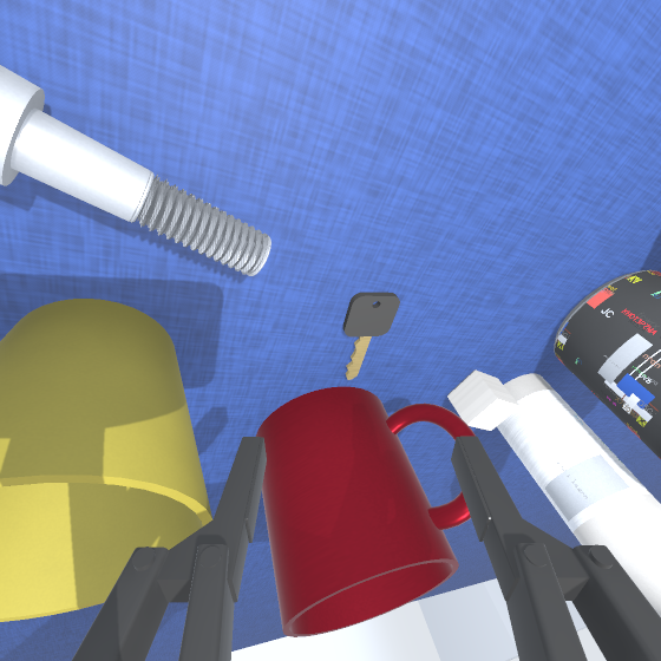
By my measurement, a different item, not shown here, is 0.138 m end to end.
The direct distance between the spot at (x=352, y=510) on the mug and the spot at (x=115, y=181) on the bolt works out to 0.145 m.
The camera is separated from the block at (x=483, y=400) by 0.223 m.
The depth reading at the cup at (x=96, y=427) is 0.088 m.
